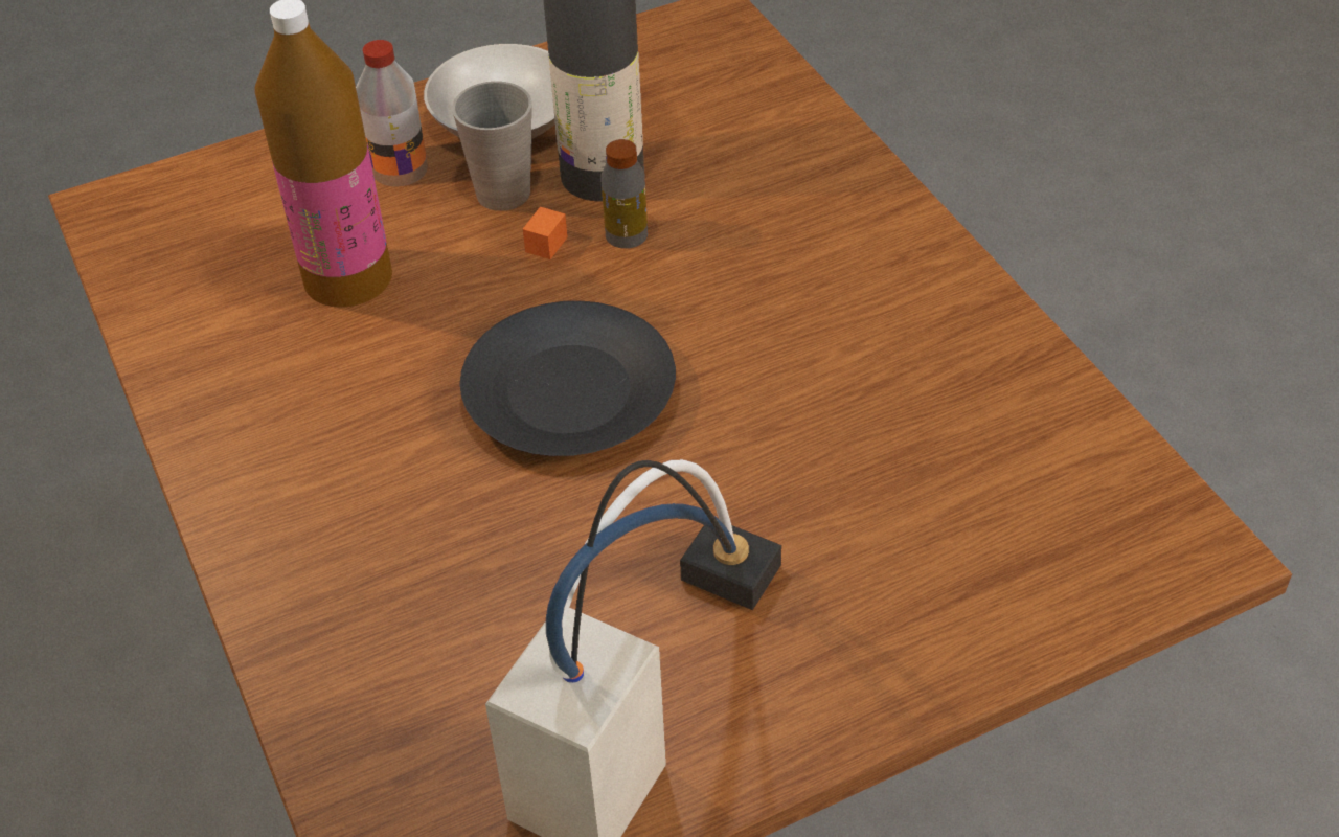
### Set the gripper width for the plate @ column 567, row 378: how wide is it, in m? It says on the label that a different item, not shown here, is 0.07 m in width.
0.2

